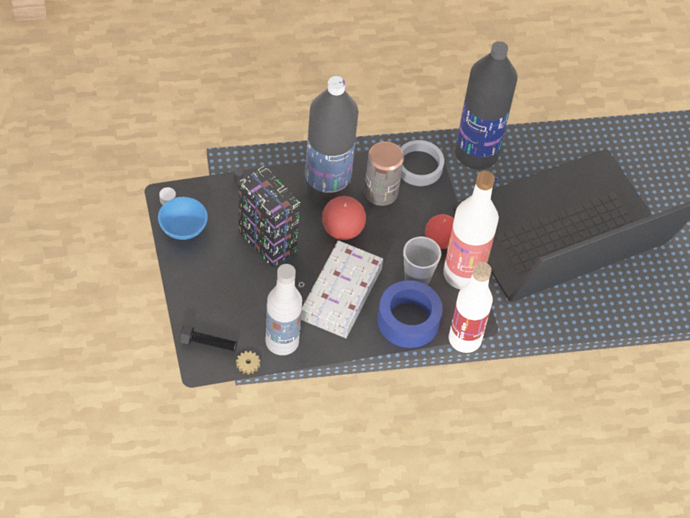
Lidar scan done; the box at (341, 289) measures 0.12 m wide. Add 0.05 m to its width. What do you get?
0.17 m.
